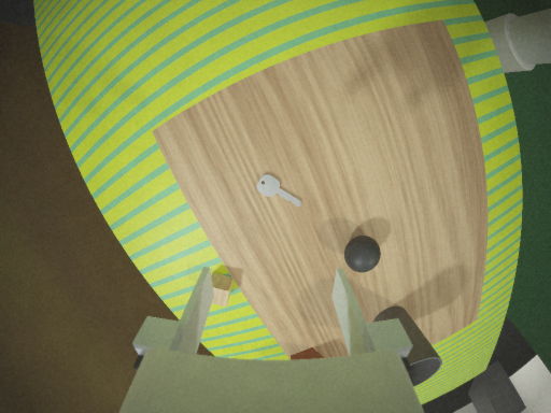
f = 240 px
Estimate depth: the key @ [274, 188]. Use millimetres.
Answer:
253 mm
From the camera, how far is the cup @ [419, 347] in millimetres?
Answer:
219 mm
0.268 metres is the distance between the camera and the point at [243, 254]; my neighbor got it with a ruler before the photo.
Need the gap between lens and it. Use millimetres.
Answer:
268 mm
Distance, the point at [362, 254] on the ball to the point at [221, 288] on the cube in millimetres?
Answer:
159 mm
